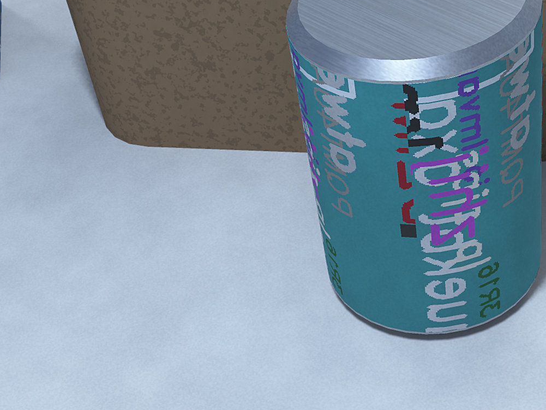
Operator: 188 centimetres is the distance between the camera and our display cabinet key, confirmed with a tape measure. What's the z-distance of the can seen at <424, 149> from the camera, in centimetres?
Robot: 32
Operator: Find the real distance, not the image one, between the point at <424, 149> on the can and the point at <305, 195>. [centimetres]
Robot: 12
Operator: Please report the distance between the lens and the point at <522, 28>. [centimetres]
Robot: 31
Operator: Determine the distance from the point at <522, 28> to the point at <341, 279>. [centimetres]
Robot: 11
